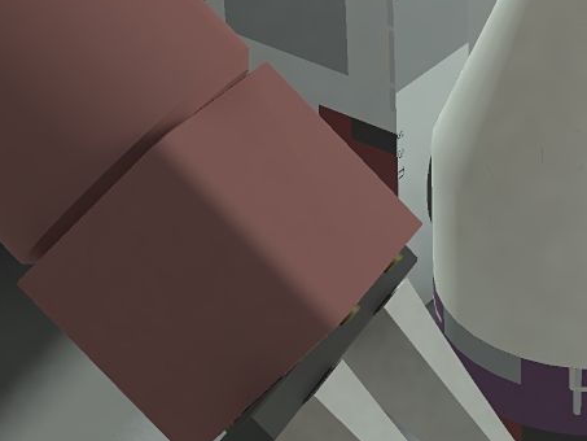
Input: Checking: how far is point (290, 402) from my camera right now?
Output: 44.5 cm
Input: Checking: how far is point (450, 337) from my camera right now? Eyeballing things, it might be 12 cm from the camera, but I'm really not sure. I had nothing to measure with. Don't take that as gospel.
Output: 58.2 cm
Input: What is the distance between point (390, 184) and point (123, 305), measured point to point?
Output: 35 cm
